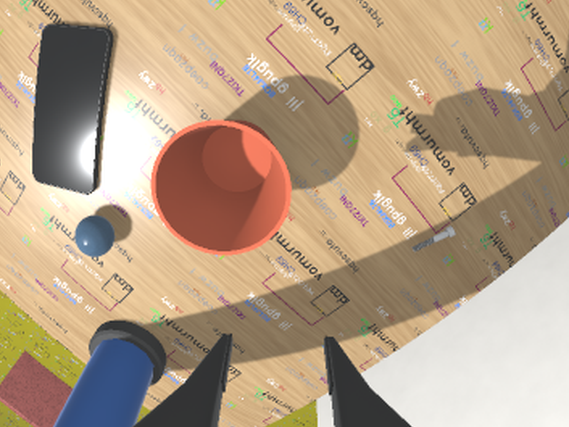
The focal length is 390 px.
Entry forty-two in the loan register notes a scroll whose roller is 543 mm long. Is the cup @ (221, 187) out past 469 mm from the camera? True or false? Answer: False
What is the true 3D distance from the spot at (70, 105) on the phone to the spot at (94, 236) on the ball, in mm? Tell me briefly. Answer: Roughly 114 mm.
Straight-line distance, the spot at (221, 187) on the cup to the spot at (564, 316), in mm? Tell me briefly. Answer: The distance is about 547 mm.
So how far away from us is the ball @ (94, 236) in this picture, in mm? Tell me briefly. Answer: 306 mm, roughly.
